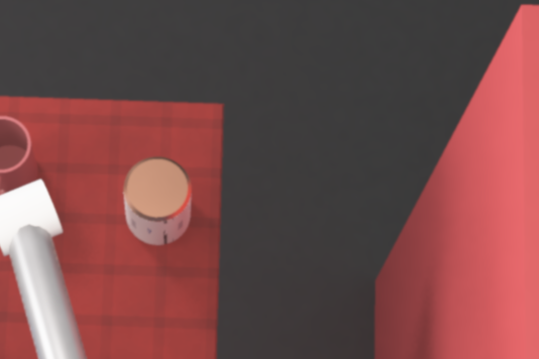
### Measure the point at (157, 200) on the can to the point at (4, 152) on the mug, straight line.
0.23 metres

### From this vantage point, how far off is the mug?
1.93 metres

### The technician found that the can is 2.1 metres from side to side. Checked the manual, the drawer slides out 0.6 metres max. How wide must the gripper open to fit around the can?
About 0.07 metres, going by the photo. Is 2.1 metres a typo?

